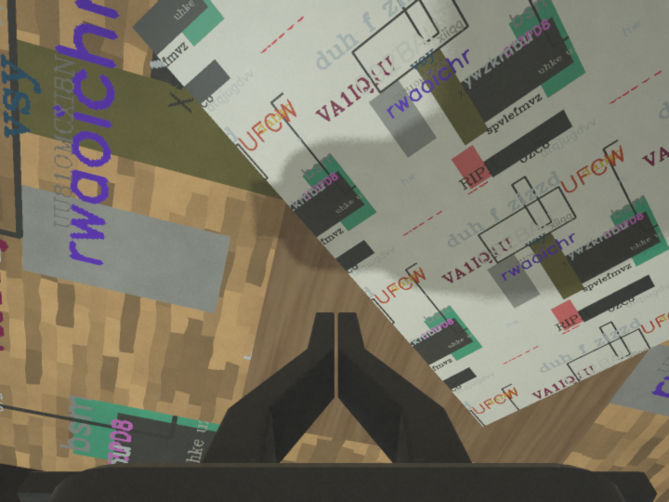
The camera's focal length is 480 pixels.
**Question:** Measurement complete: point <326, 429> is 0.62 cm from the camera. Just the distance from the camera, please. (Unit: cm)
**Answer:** I think there's been a mix-up: it looks like 31.5 cm, not 0.62 cm.

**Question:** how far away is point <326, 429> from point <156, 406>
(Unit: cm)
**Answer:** 11 cm

